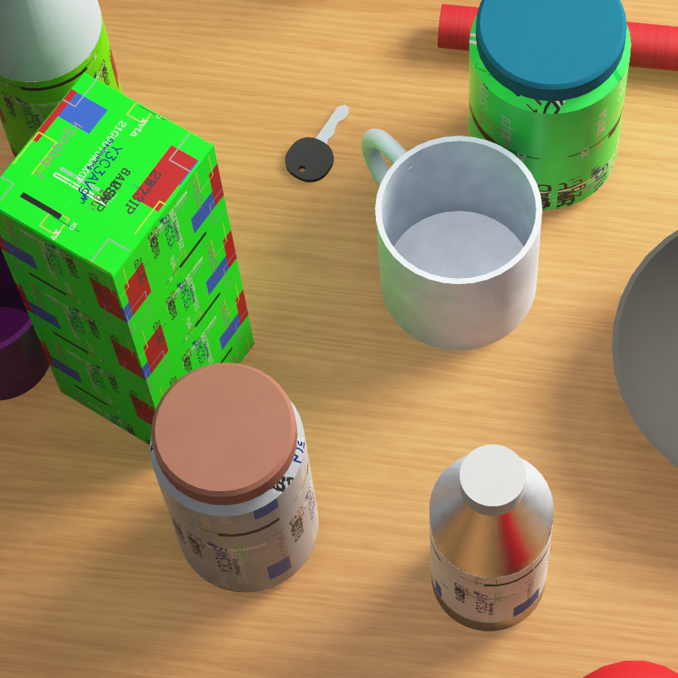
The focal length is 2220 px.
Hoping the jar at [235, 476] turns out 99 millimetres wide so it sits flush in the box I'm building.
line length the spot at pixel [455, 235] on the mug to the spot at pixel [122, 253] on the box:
285 millimetres
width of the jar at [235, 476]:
69 millimetres
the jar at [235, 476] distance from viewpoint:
1013 millimetres
